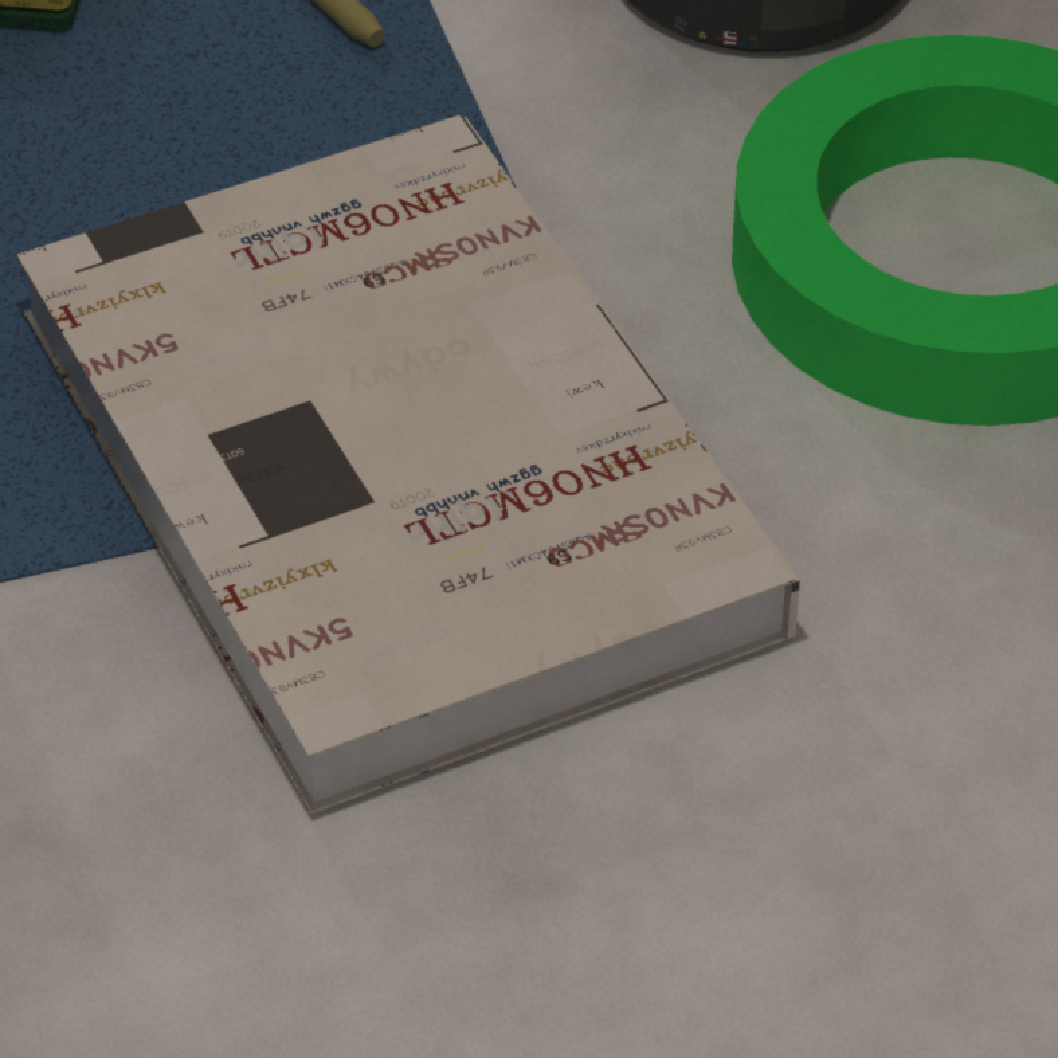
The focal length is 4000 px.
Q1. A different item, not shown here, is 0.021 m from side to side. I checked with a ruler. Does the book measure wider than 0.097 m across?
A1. Yes.

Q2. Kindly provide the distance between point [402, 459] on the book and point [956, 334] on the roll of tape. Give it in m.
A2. 0.134 m.

